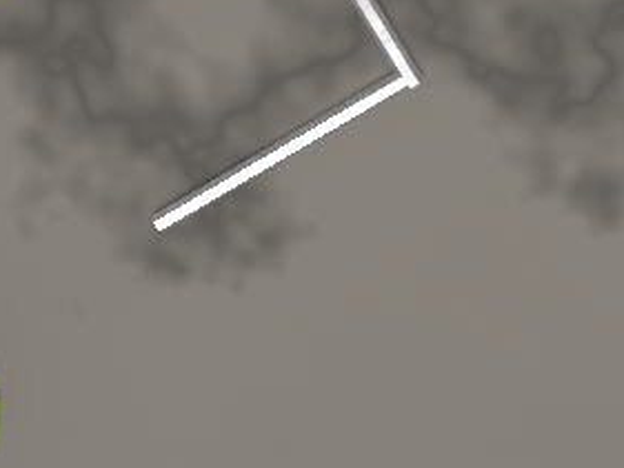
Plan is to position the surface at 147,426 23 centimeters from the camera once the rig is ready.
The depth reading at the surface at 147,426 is 24.7 centimeters.
